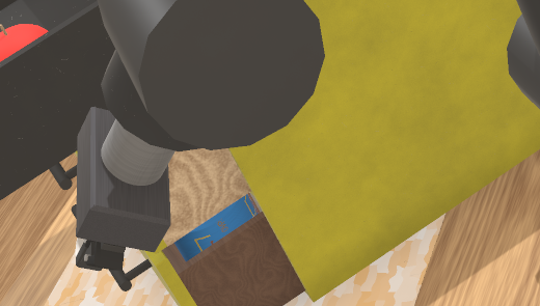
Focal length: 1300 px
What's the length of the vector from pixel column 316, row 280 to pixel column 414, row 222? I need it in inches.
The distance is about 4.1 inches.
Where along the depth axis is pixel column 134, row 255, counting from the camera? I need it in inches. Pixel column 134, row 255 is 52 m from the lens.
Roughly 51.8 inches. The 52 m figure must have the wrong number or unit.
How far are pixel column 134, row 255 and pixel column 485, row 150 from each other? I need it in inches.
About 14.8 inches, straight-line.
